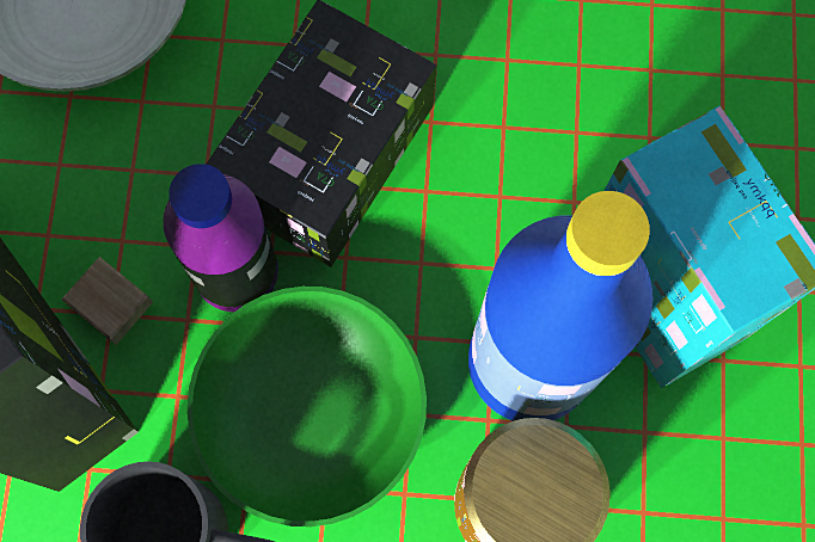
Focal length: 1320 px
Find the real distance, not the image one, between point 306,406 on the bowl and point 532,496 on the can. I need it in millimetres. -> 171
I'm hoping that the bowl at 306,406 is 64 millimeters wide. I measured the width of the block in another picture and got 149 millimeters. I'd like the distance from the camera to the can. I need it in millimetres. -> 665
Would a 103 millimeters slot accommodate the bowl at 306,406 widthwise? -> No.
